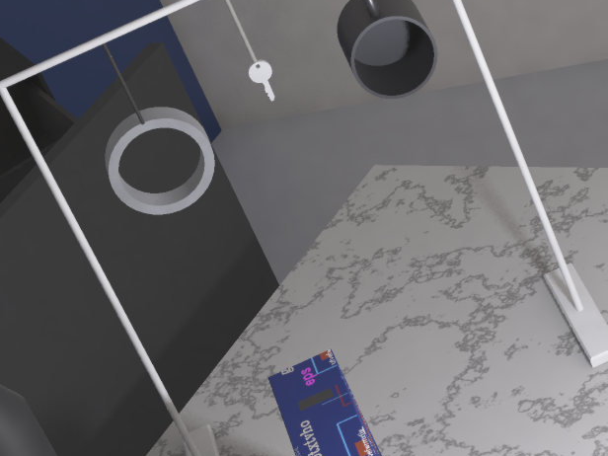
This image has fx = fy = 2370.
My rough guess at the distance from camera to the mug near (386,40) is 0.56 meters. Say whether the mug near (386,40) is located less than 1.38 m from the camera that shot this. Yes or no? no
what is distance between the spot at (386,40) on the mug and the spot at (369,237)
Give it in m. ~0.43 m
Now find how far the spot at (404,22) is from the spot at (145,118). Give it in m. ~0.24 m
